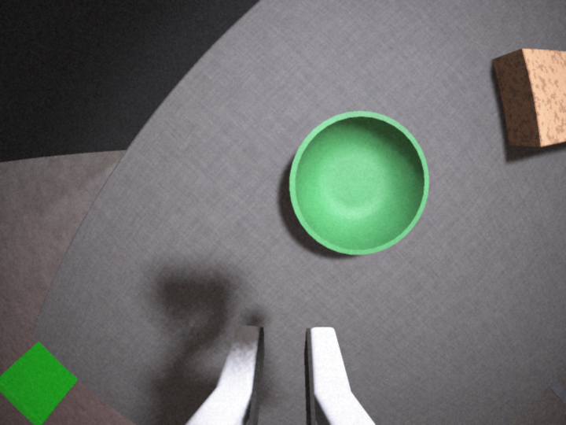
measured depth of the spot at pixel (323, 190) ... 18cm.
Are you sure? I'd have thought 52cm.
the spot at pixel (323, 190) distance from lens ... 18cm.
